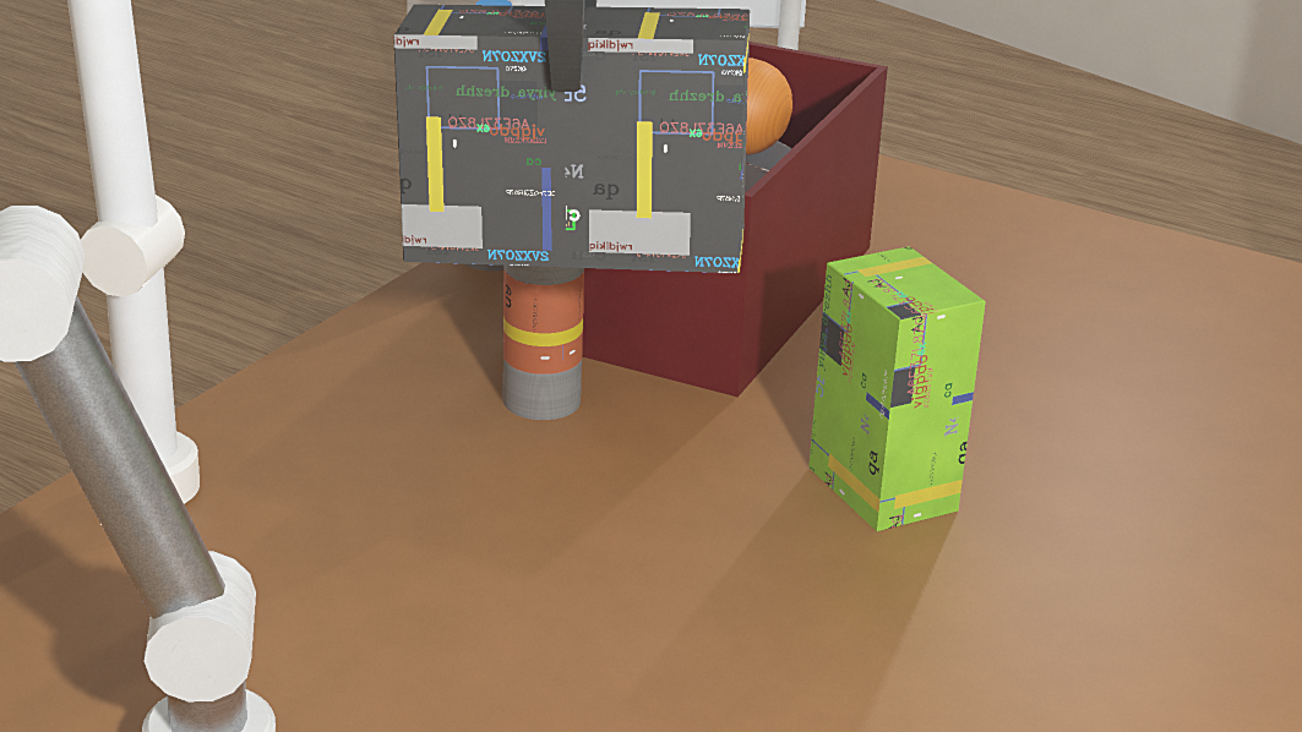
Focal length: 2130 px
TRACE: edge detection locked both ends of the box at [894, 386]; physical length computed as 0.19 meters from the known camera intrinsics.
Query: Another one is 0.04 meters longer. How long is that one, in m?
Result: 0.23 meters
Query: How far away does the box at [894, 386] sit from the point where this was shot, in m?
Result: 1.38 meters
